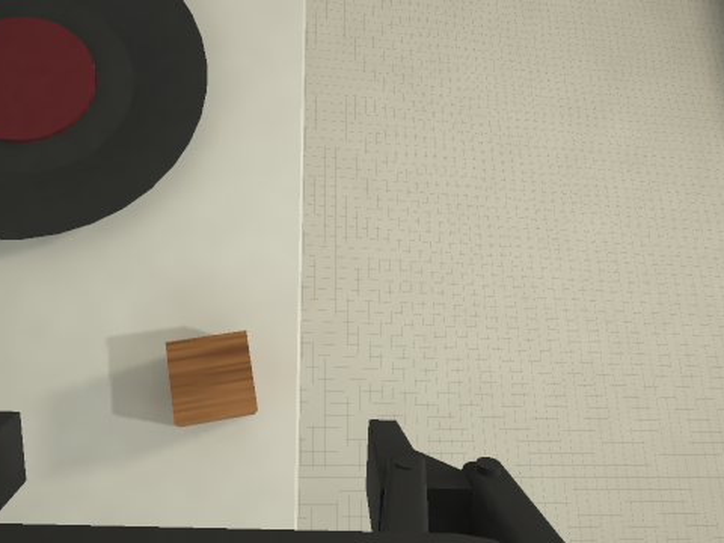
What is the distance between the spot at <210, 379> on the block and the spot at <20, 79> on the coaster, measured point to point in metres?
0.23
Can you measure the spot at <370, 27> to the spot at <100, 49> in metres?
1.319
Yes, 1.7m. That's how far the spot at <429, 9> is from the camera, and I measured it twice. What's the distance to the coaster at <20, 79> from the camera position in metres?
0.369
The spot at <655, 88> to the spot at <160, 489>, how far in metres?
1.87
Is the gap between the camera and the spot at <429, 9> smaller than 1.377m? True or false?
False.
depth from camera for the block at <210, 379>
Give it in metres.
0.309
